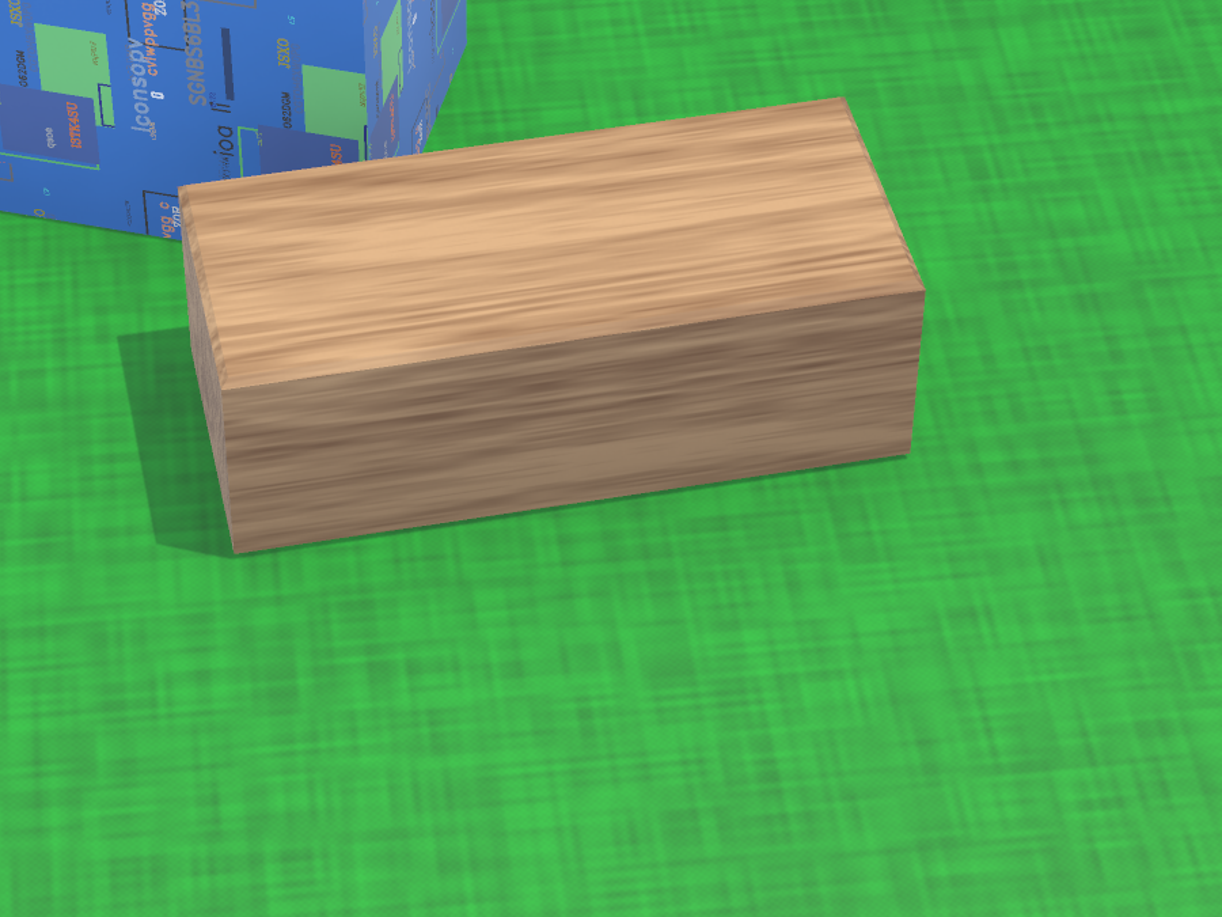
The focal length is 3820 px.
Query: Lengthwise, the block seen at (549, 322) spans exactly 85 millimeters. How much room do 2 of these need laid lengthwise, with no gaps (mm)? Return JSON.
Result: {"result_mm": 170}
